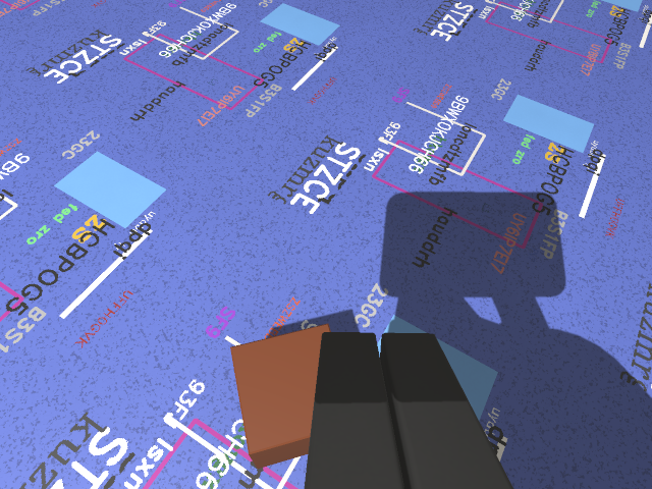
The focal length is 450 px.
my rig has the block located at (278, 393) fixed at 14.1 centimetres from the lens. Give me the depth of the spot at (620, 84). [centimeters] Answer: about 29 centimeters
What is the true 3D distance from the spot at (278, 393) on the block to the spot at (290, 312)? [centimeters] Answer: about 5.5 centimeters
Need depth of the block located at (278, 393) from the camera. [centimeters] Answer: 14.1 centimeters
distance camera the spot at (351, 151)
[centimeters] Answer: about 24.6 centimeters
